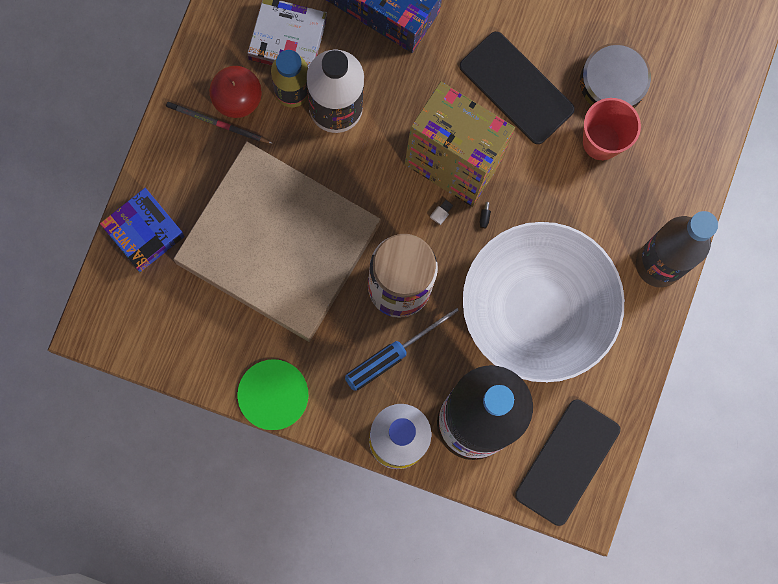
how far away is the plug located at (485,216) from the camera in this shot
about 183 cm
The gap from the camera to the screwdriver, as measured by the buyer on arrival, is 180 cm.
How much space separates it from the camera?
180 cm
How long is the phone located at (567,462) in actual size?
about 15 cm
